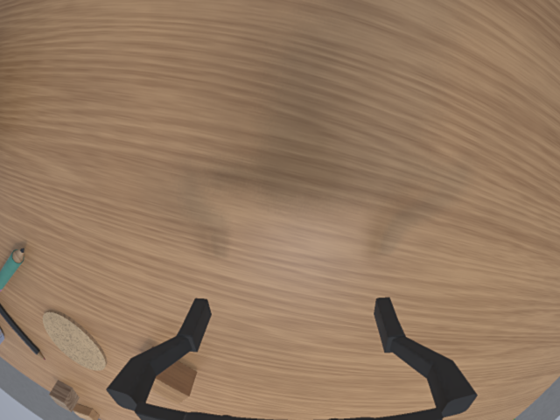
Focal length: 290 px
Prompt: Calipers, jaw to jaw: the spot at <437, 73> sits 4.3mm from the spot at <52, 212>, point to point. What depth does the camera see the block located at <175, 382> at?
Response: ~207mm

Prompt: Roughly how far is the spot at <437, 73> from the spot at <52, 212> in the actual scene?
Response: 4.3mm can't be right. It looks like about 278mm.

